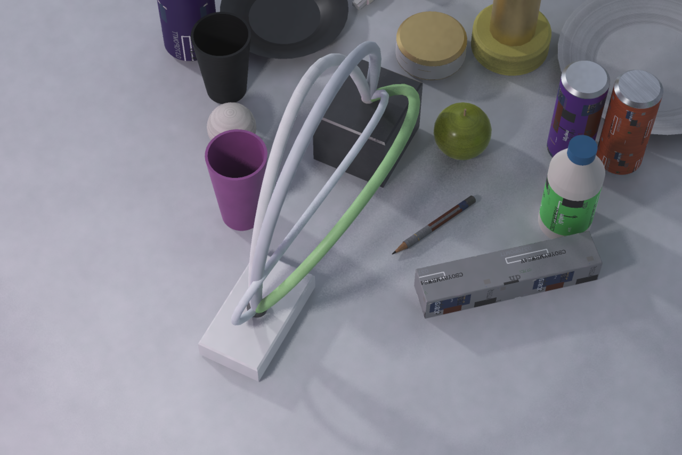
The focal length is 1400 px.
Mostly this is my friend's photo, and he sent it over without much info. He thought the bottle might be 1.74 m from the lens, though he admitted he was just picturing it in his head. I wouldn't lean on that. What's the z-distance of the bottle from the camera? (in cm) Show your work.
Real size ~ 5.8 cm
Edges: (545, 181), (599, 194)
Apparent size = sqrt((599 - 545)**2 + (194 - 181)**2) = 56 px
Distance = focal length * real size / apparent size = 1400 * 5.8 / 56 = 145.0 cm
